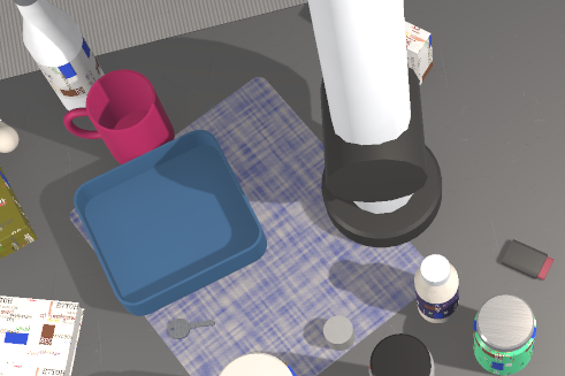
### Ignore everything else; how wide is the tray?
Somewhere near 0.18 metres.

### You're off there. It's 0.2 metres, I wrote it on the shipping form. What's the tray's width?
Based on your figure, 0.2 metres.

